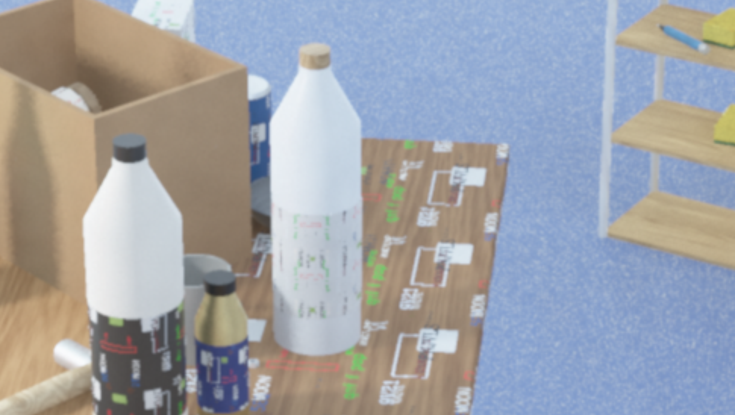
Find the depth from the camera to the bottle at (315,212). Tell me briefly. Close to 2.57 m.
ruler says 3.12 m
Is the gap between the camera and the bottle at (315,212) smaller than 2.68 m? no
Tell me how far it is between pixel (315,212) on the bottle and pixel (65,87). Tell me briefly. 0.62 m
